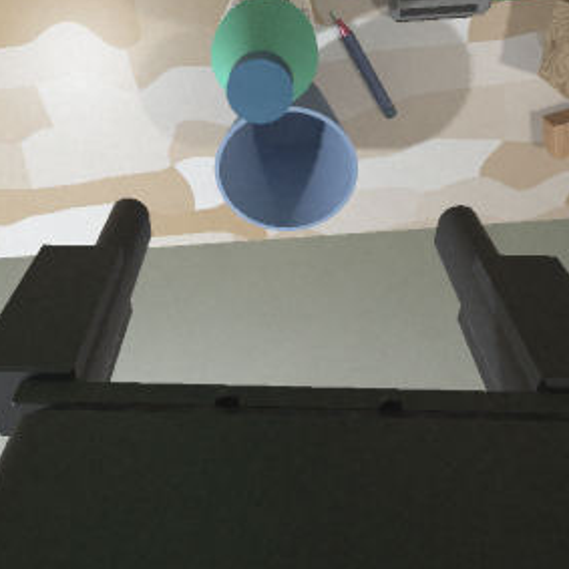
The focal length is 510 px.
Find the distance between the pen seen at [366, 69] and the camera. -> Approximately 0.352 m.
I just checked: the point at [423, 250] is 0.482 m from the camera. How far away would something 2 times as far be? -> 0.964 m.
